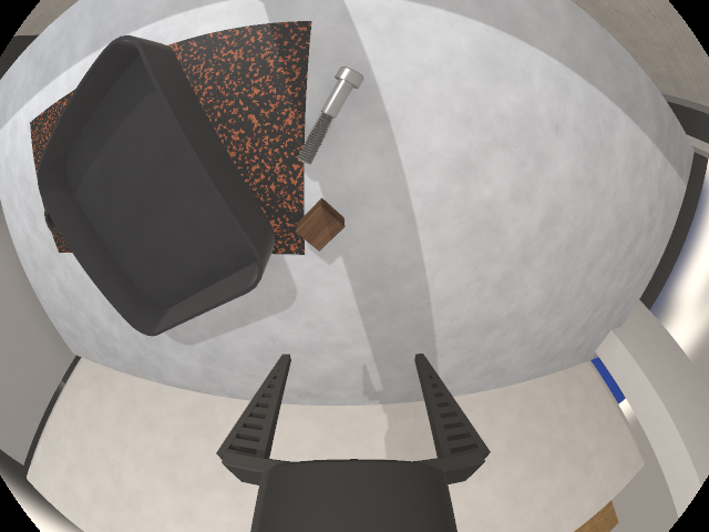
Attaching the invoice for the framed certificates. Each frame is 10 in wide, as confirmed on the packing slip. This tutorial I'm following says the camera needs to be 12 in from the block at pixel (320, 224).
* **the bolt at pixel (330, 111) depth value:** 7.8 in
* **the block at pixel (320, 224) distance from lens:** 9.9 in
